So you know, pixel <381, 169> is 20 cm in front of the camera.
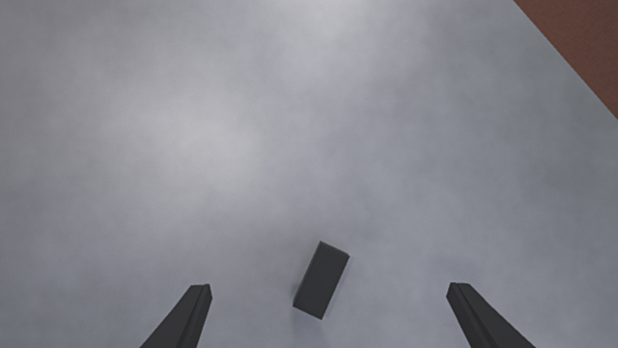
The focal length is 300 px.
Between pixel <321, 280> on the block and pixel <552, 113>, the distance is 19 cm.
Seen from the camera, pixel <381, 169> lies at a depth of 20 cm.
